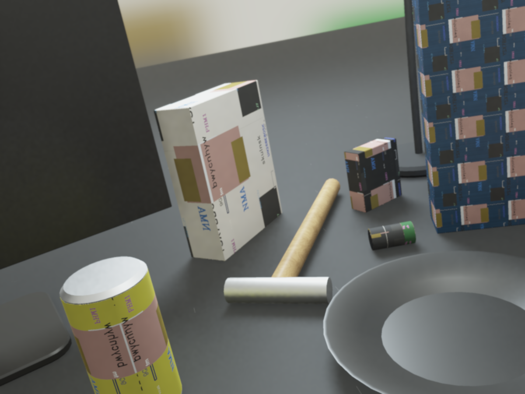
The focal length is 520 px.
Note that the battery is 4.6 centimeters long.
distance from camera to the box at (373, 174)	61.7 centimeters
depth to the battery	51.7 centimeters
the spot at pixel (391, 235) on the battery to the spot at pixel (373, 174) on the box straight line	12 centimeters
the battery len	4.6 centimeters
